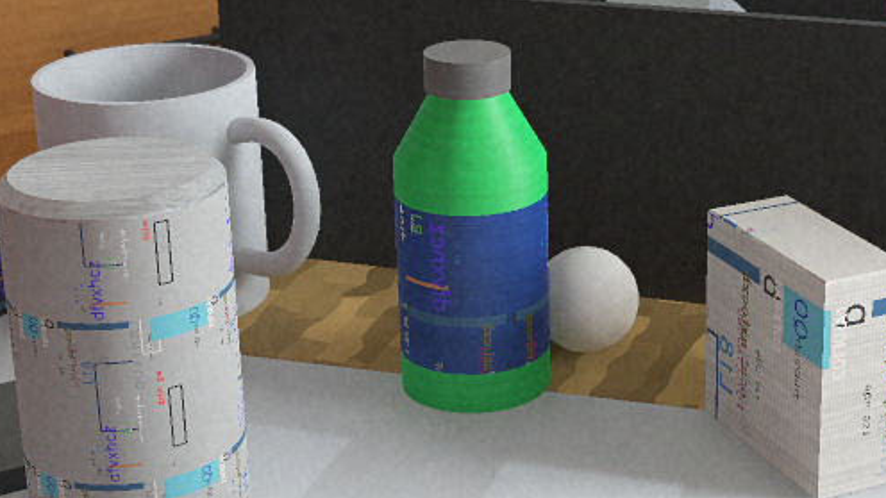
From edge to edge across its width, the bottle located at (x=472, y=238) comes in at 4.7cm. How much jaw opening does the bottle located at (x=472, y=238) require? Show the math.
True size ~ 4.7 cm (from the question)
No estimate is needed, so the answer is 4.7 cm.
